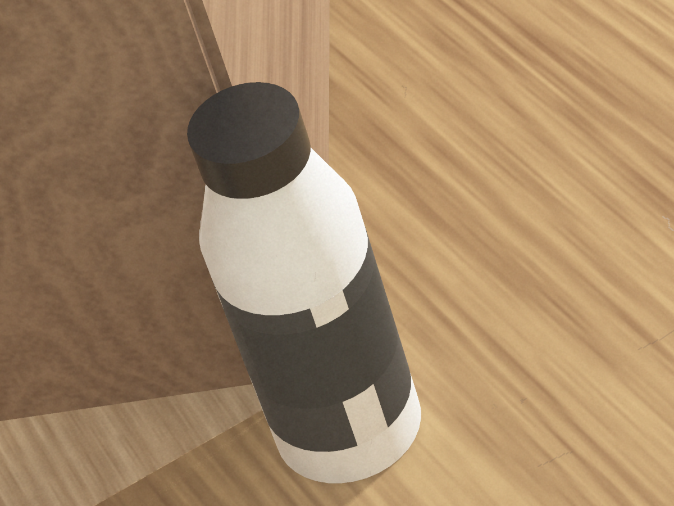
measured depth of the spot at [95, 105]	635 millimetres.
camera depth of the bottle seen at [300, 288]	625 millimetres.
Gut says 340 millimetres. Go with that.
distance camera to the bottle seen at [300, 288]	625 millimetres.
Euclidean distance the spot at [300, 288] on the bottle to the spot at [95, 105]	75 millimetres.
